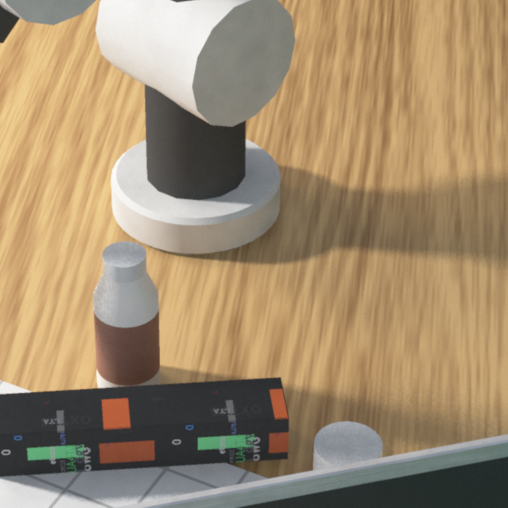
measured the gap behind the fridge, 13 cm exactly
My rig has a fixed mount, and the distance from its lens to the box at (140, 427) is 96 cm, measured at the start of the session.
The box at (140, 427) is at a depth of 96 cm.
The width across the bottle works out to 3.6 cm.
